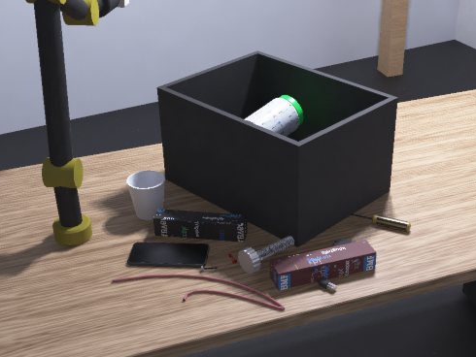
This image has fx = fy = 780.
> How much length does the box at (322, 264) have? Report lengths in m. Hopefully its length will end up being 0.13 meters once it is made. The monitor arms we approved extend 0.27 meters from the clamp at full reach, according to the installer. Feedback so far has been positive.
0.2
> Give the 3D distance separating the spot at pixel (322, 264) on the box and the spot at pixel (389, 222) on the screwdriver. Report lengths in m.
0.23
